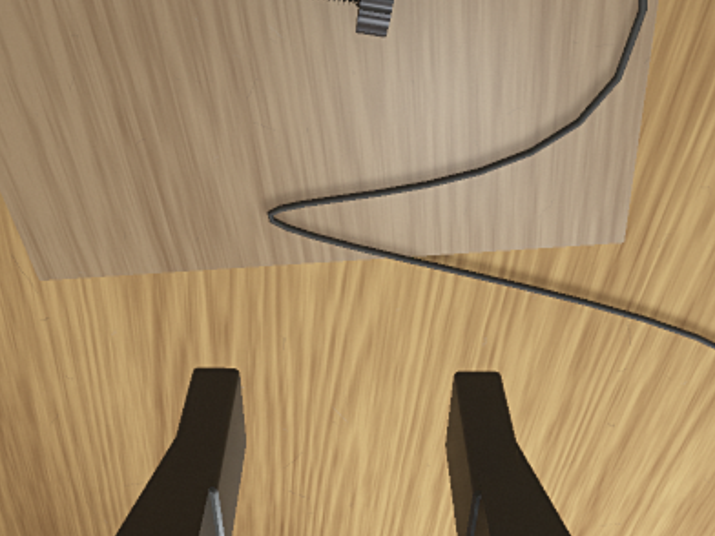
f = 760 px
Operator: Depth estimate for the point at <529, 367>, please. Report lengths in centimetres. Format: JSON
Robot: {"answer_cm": 39.7}
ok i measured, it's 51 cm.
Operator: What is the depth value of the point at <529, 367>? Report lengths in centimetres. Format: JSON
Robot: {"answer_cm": 51}
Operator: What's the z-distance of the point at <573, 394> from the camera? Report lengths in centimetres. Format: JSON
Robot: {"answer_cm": 52.4}
